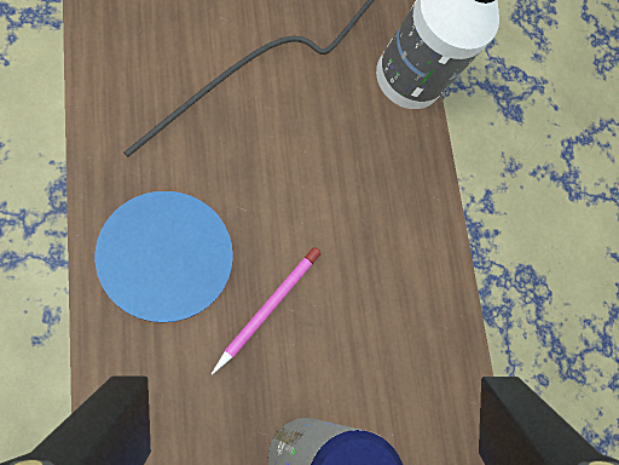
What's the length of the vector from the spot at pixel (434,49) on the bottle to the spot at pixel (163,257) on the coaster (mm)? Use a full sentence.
The direct distance between the spot at pixel (434,49) on the bottle and the spot at pixel (163,257) on the coaster works out to 252 millimetres.

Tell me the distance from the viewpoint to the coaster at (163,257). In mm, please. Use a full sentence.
The coaster at (163,257) sits 428 millimetres from the camera.

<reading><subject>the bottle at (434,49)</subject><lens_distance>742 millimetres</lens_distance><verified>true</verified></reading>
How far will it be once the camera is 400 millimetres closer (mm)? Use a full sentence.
That would be 342 millimetres.

